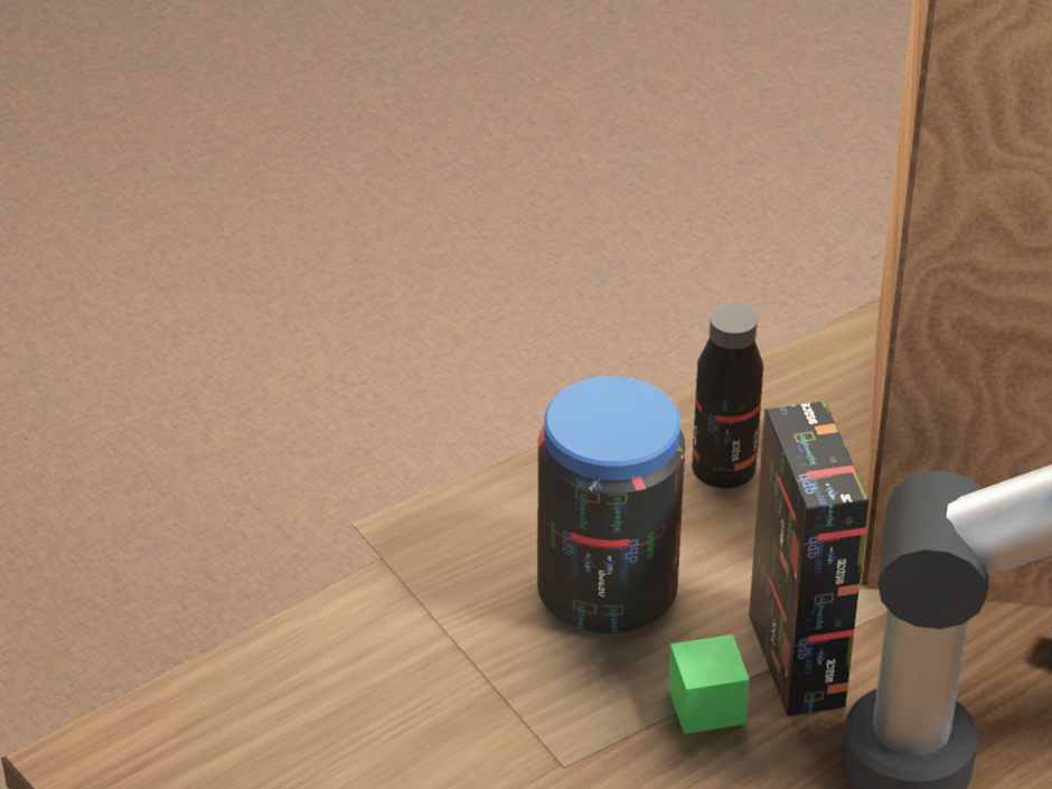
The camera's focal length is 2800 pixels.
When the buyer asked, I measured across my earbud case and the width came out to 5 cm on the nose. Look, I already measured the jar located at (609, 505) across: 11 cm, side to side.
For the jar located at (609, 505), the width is 11 cm.
